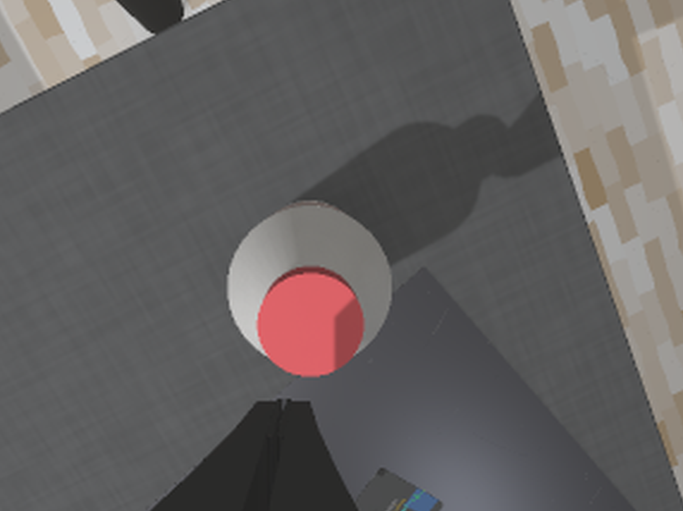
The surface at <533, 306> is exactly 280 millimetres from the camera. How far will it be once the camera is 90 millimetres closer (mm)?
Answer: 190
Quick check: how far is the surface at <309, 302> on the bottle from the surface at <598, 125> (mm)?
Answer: 981
